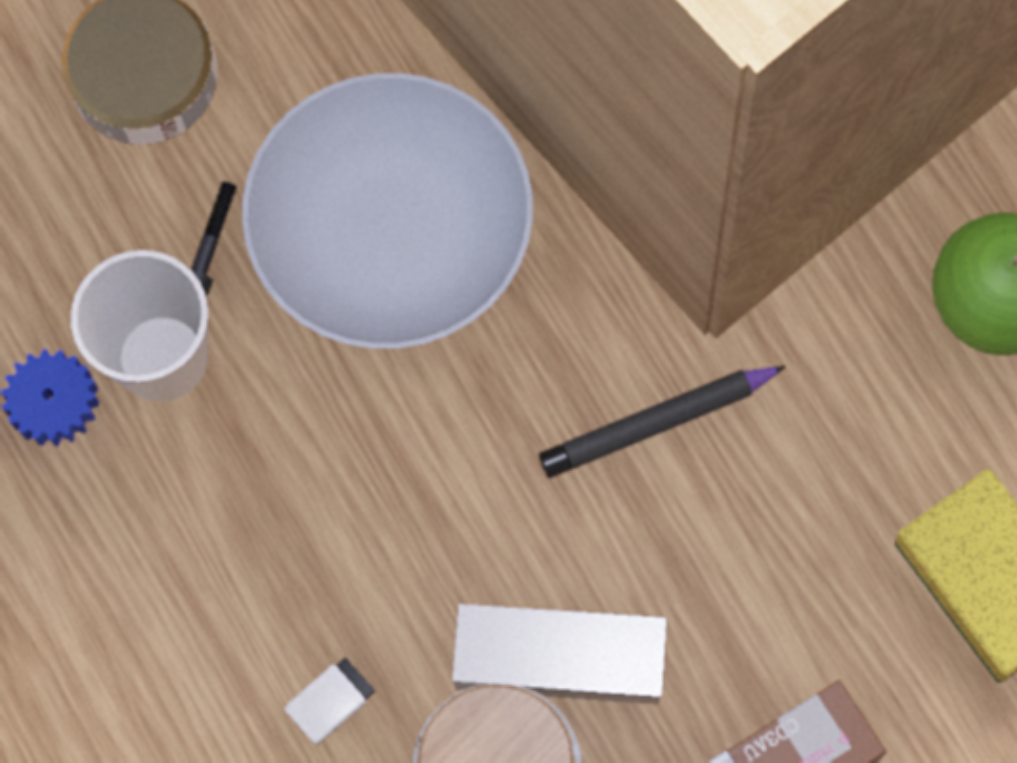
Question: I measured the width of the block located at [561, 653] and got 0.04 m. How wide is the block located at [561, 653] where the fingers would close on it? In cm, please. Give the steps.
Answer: Actual size ~ 4.0 cm (as stated)
There's nothing to calculate: the width is 4.0 cm.
